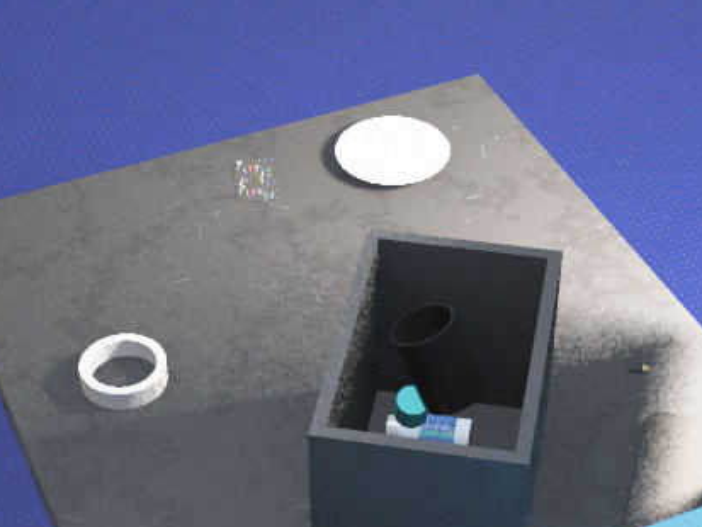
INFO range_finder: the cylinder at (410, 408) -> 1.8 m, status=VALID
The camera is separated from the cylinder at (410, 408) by 1.8 m.
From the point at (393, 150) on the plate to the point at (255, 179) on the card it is 0.2 m.
